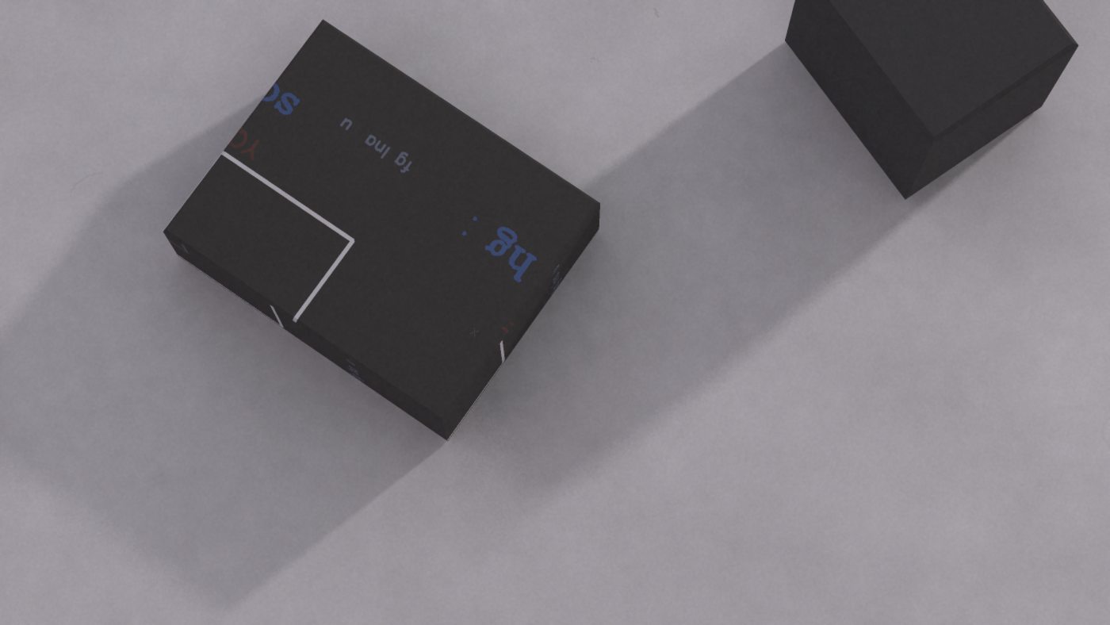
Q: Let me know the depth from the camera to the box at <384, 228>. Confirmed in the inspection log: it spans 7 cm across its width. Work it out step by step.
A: Real span = 7.0 cm (as stated)
Edge pixels: (241, 128), (529, 326)
Span in pixels = √((529 - 241)² + (326 - 128)²) = 349 px
Focal length ≈ 2390 px
Depth = focal length · real span / span in pixels = 2390 · 7.0 / 349 = 47.9 cm
